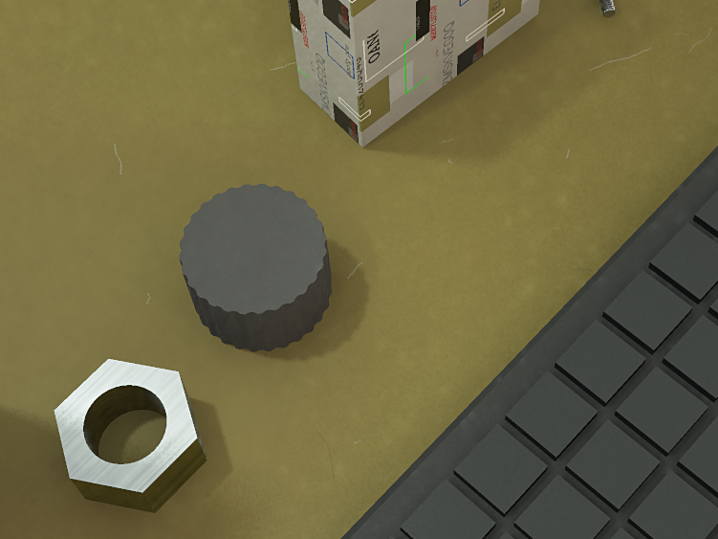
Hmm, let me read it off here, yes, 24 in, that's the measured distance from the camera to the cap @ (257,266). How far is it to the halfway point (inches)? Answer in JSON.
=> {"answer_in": 12}
